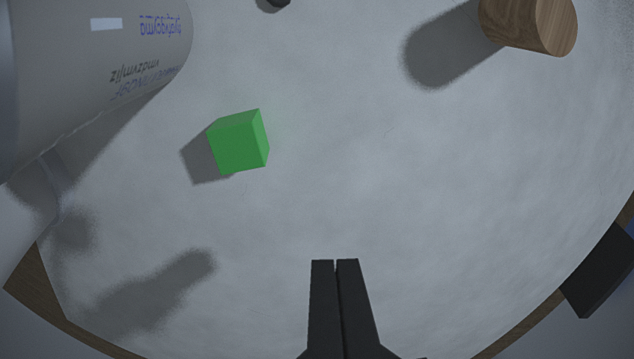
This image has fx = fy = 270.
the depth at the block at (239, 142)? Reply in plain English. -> The distance between the lens and the block at (239, 142) is 5.3 inches.
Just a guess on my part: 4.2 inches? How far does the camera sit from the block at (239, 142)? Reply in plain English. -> Seen from the camera, the block at (239, 142) lies at a depth of 5.3 inches.
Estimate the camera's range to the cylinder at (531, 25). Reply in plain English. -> The z-distance from the camera to the cylinder at (531, 25) is 3.5 inches.
